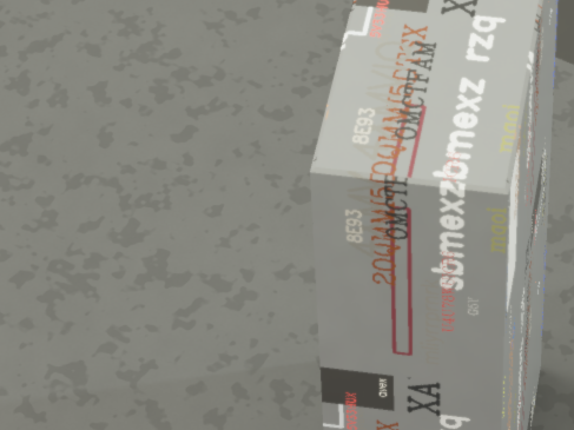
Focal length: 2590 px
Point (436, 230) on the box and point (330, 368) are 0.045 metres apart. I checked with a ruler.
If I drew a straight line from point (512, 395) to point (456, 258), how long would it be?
0.06 metres
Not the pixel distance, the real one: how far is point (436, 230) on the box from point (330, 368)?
0.045 metres
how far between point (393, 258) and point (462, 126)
0.026 metres
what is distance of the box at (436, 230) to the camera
0.431 metres
